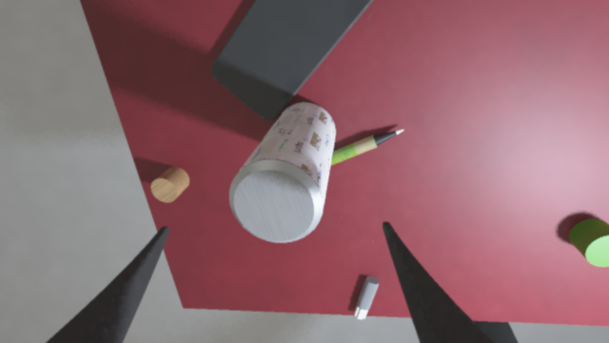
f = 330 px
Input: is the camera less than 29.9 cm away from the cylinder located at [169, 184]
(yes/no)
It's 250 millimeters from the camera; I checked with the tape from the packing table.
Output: Yes.
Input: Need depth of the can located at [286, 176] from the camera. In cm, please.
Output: 13.7 cm.
